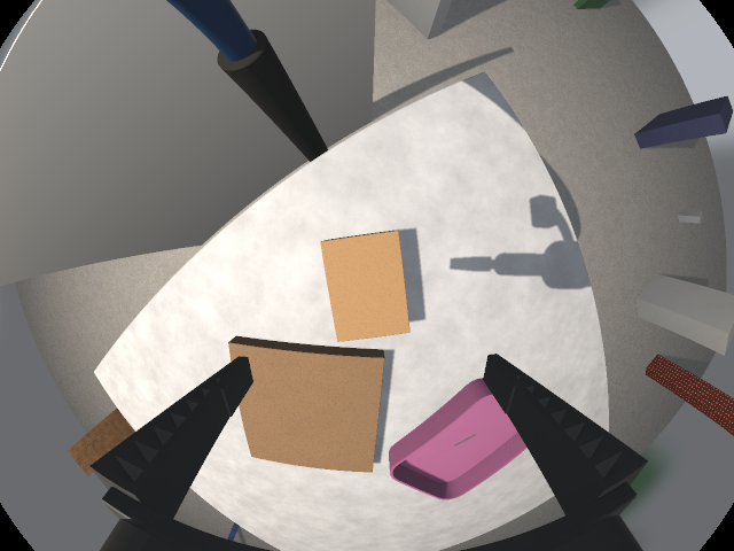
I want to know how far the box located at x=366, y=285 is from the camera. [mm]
320
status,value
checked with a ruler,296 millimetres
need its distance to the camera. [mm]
296
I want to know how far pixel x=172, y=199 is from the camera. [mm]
642
